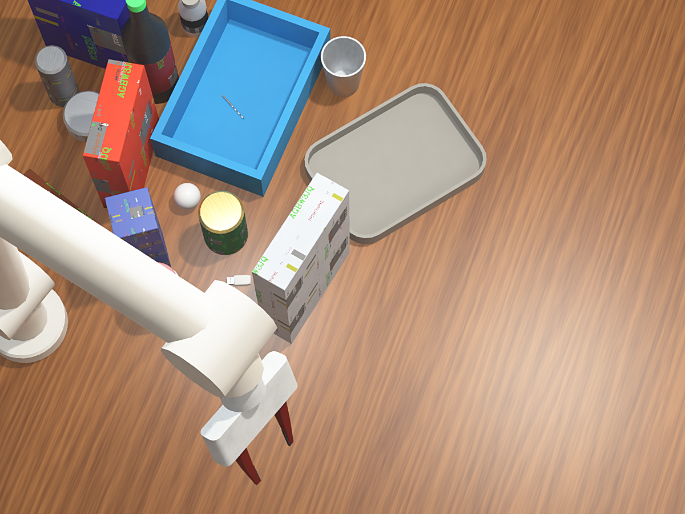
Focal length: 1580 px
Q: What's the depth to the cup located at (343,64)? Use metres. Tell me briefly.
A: Somewhere near 2.72 m.
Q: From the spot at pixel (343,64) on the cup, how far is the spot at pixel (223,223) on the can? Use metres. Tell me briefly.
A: Approximately 0.39 m.
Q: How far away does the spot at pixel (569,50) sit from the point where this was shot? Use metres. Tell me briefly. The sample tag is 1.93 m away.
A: Depth: 2.75 m.
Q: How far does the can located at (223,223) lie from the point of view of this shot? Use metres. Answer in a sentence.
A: The camera is 2.52 m from the can located at (223,223).
